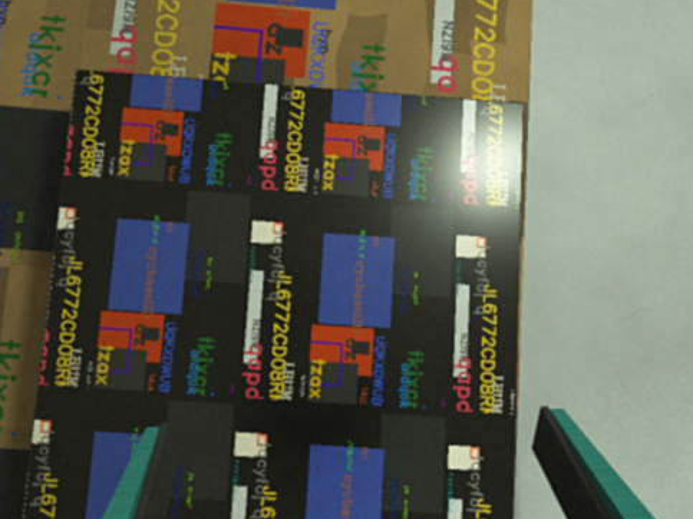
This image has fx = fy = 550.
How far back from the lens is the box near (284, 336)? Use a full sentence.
Seen from the camera, the box near (284, 336) lies at a depth of 247mm.
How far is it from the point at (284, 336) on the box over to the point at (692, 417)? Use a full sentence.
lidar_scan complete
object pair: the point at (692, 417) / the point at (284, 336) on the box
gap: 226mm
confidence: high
The distance from the point at (284, 336) on the box to the point at (692, 417) is 226mm.
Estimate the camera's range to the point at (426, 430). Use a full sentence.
The distance between the lens and the point at (426, 430) is 249mm.
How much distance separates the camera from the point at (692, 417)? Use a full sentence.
The camera is separated from the point at (692, 417) by 307mm.
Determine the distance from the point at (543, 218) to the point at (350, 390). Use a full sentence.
A straight line from the point at (543, 218) to the point at (350, 390) would be 148mm long.
